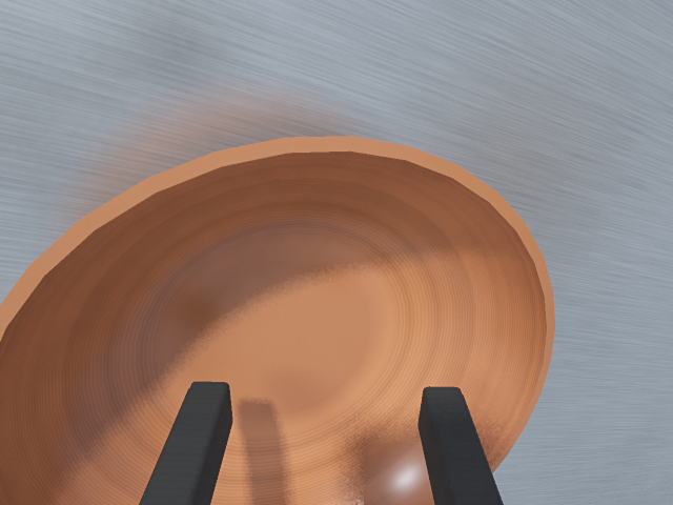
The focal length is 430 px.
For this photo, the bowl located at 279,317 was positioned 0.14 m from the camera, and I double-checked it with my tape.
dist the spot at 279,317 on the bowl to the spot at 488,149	0.088 m
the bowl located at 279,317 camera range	0.14 m
